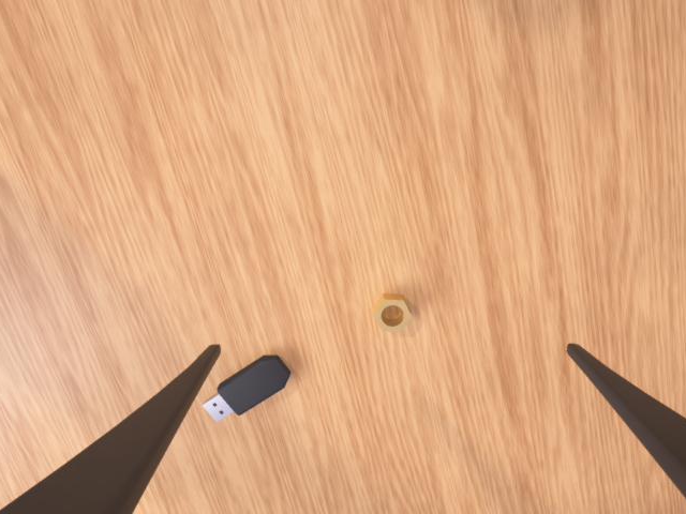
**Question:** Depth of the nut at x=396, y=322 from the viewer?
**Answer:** 9.3 inches

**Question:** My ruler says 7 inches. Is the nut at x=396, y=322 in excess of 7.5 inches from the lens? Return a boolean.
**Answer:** false

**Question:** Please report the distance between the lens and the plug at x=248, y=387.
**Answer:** 7.3 inches

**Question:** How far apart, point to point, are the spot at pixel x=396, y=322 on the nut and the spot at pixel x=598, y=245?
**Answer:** 3 inches

